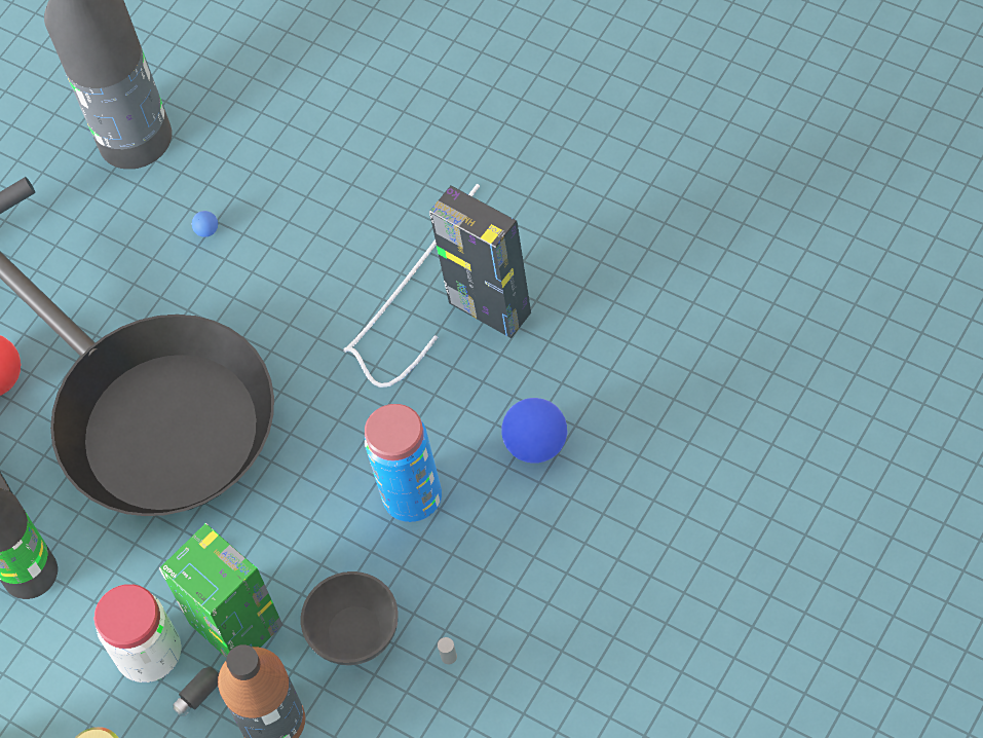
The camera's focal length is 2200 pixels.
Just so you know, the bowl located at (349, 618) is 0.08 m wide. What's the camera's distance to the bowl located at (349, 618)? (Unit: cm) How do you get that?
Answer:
Real span ≈ 8.0 cm (your figure)
Edge pixels: (301, 618), (398, 618)
Span in pixels = 398 − 301 = 97 px
Depth = focal length × real span ÷ span in pixels = 2200 × 8.0 ÷ 97 = 181.4 cm
